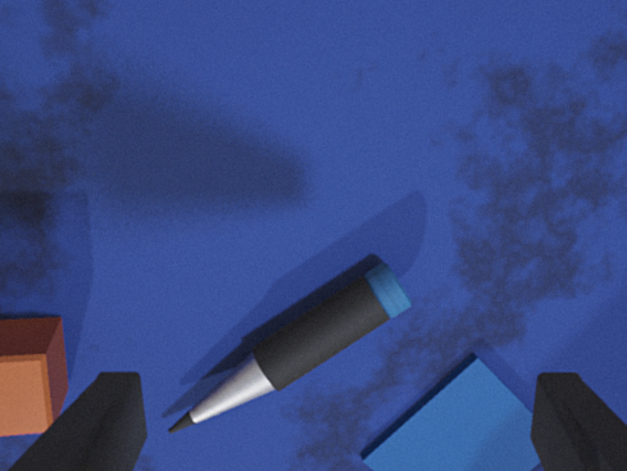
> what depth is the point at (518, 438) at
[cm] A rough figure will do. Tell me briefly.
It's 26 centimetres away.
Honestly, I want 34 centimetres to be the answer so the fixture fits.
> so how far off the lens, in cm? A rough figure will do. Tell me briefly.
The point at (518, 438) sits about 26 centimetres away.
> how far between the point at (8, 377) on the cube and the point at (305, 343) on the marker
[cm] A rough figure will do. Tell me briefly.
Around 9 centimetres.
